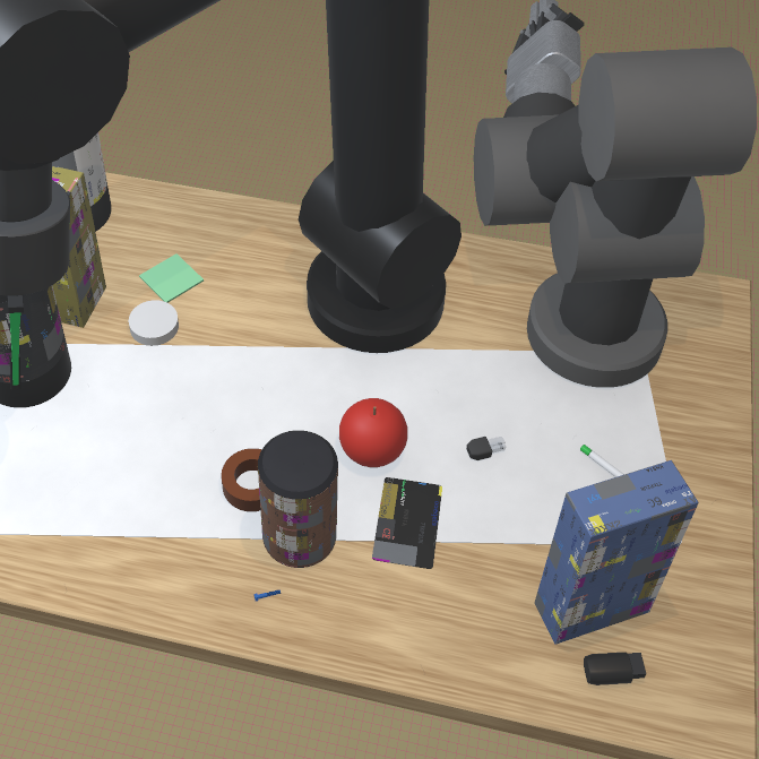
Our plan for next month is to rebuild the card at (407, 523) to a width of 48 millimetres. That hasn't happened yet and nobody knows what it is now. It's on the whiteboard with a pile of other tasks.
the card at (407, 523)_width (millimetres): 54
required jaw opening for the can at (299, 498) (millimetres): 62
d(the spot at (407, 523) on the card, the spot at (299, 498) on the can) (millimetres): 158
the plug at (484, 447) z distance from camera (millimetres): 1110
